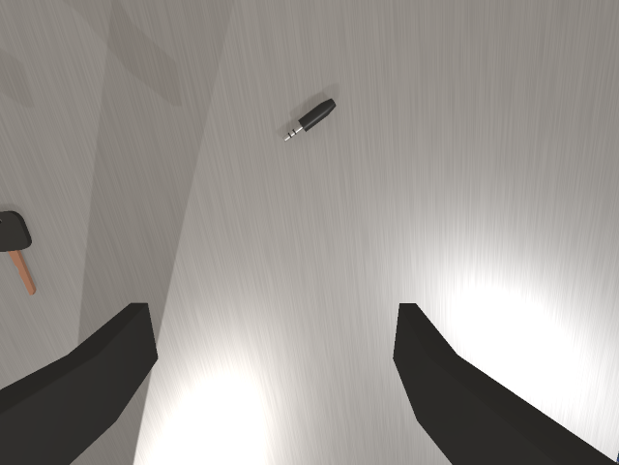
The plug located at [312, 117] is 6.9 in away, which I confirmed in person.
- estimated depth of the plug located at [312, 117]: 6.9 in
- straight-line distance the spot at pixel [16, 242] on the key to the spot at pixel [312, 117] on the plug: 8.5 in
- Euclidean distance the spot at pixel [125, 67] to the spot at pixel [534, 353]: 14.2 in
